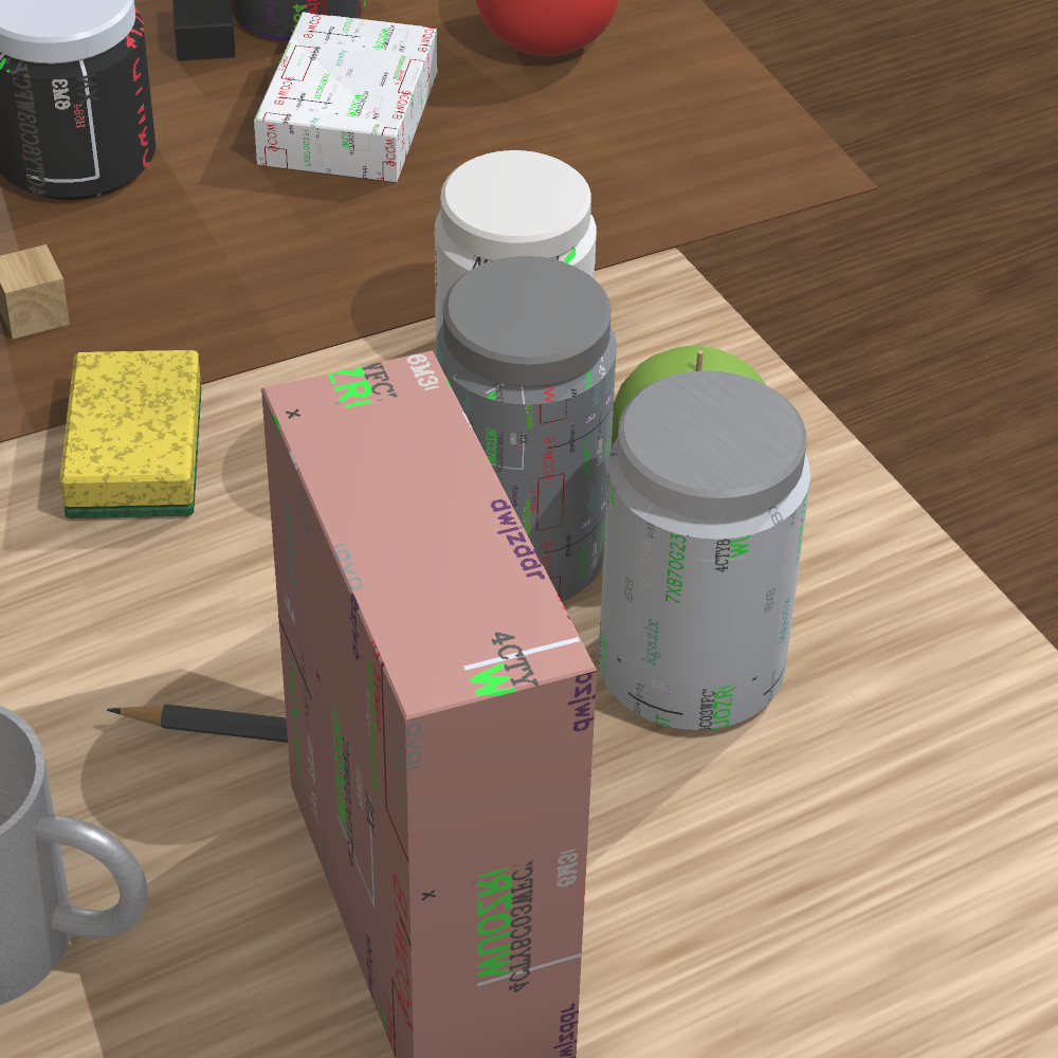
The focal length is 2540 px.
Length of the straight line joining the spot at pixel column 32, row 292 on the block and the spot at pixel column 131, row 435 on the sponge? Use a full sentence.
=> The vector from the spot at pixel column 32, row 292 on the block to the spot at pixel column 131, row 435 on the sponge has a length of 11.2 cm.
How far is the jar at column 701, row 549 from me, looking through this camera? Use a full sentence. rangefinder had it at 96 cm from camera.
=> Seen from the camera, the jar at column 701, row 549 lies at a depth of 96 cm.
